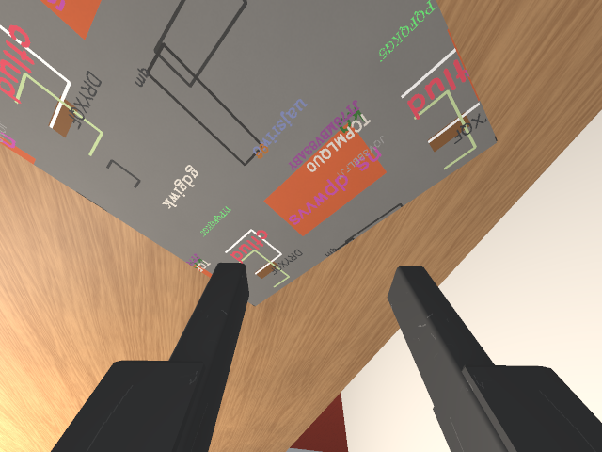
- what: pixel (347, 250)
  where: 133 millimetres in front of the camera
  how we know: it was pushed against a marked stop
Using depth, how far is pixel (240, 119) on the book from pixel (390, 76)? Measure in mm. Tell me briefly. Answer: 58 millimetres
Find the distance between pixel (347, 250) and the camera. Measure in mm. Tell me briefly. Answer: That's given as 133 millimetres.
